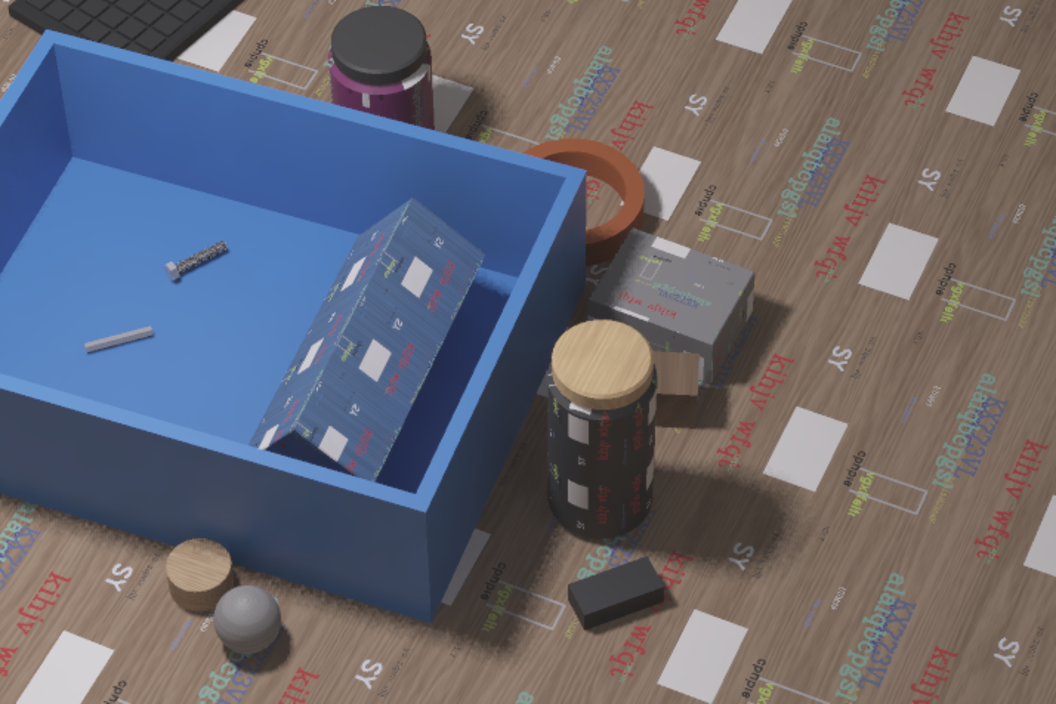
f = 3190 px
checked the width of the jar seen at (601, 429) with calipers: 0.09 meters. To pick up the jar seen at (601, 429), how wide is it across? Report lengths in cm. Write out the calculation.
True size = 9.0 cm, as given
Answer: 9.0 cm
